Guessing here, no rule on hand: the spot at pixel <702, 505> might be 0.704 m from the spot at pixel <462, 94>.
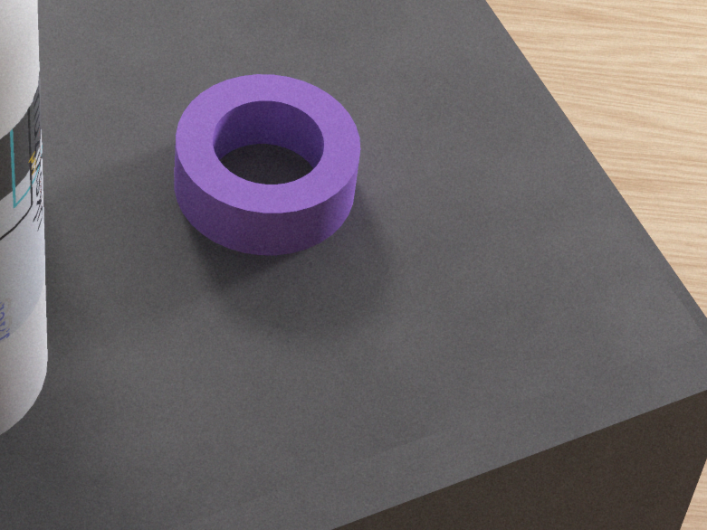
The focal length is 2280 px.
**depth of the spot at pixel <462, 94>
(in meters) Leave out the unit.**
0.698

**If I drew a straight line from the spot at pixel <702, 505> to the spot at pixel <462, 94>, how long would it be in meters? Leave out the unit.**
0.299

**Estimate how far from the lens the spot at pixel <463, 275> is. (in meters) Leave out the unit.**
0.654

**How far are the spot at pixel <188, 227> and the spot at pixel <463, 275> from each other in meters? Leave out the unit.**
0.08

